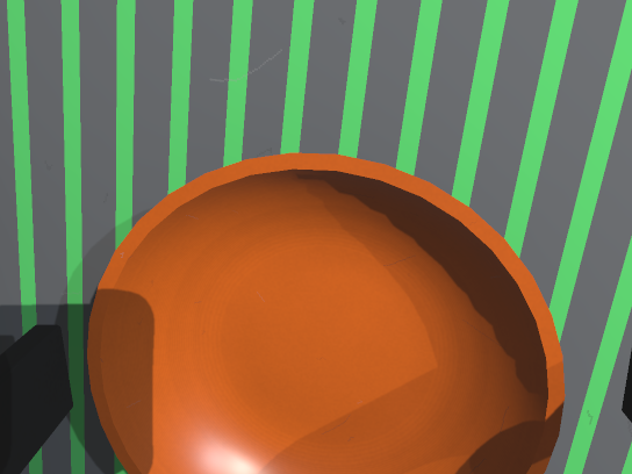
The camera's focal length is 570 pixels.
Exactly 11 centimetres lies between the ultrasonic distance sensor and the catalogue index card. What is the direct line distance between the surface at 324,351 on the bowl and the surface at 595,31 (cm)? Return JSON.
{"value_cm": 9}

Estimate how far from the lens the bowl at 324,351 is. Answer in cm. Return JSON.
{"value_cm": 14}

